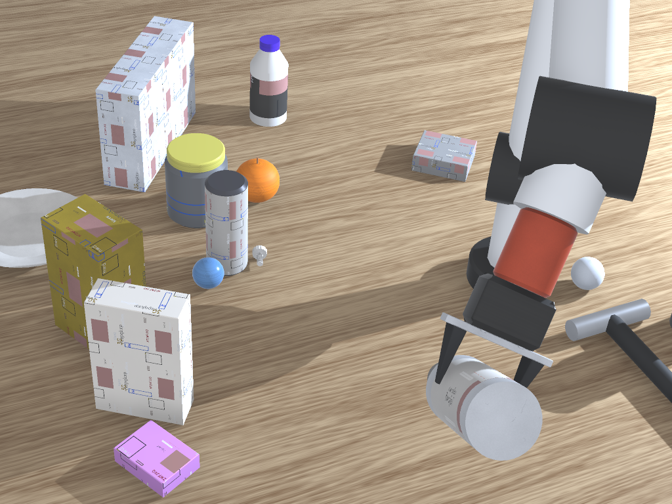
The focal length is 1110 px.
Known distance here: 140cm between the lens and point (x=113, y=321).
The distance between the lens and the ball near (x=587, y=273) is 173.2cm.
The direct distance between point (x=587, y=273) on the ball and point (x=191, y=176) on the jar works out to 64.1cm.
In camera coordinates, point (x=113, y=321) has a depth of 140cm.
